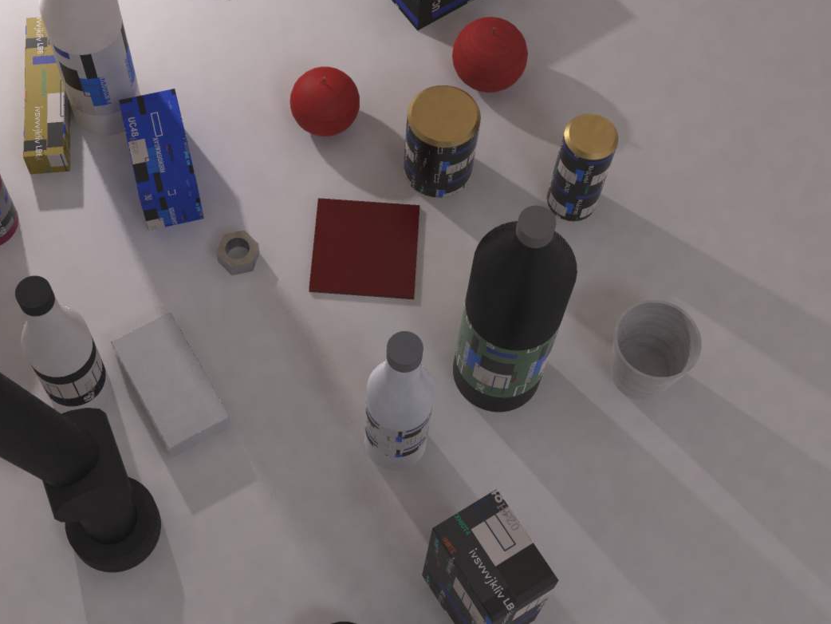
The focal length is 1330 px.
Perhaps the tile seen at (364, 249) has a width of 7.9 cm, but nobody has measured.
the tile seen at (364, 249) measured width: 10.8 cm
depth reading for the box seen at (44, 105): 142.4 cm
